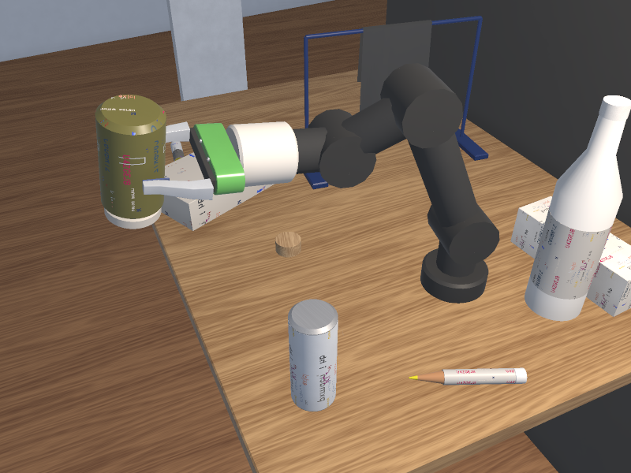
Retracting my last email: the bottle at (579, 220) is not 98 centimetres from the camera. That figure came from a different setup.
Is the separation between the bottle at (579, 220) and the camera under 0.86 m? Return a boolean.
True

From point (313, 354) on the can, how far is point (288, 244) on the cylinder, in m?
0.306

